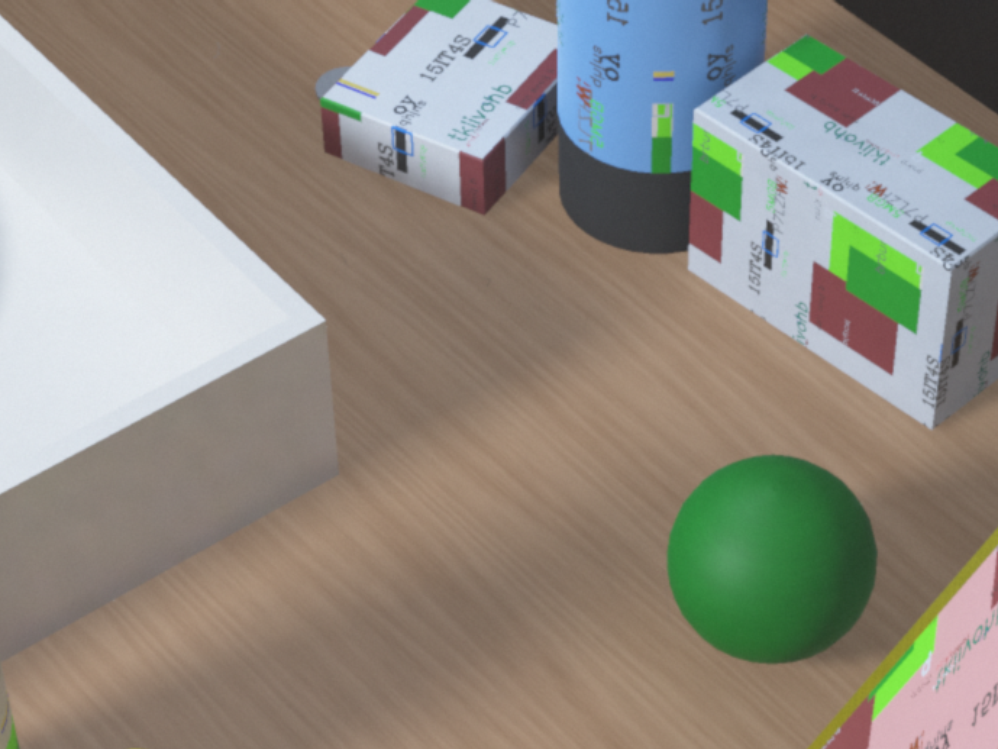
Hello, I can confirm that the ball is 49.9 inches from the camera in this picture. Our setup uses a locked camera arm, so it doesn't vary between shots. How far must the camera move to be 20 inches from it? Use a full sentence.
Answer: That comes to 29.9 inches.
